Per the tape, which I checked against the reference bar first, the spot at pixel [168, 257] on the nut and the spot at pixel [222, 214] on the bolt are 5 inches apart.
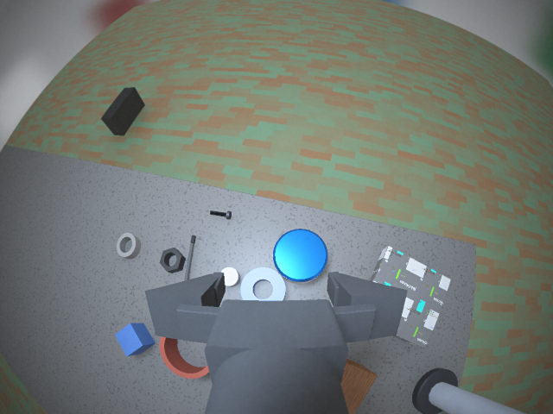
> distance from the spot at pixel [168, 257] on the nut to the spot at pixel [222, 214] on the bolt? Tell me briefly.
Straight line: 5 inches.
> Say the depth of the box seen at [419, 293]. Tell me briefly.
13 inches from the camera.
